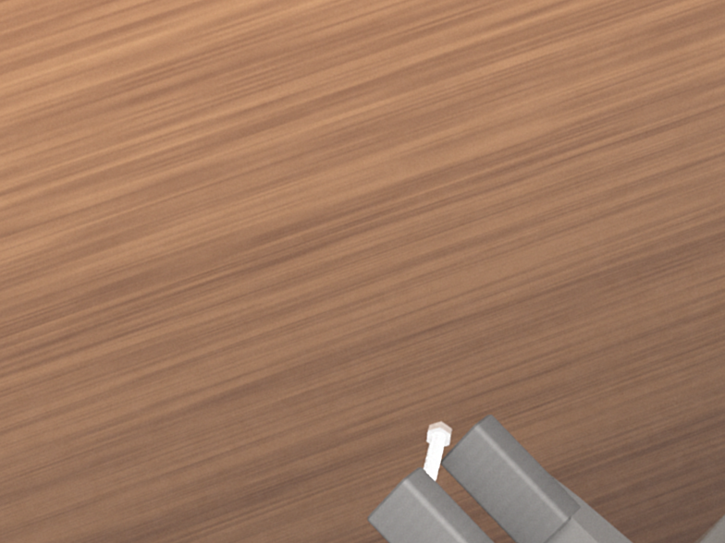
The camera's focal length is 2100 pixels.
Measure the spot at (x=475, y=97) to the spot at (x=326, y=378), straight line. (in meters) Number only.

0.175

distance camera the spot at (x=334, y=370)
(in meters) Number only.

0.636

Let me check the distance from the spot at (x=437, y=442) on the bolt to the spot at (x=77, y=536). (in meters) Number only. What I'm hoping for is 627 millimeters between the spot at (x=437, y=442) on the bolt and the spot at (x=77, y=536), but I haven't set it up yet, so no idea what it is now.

0.297

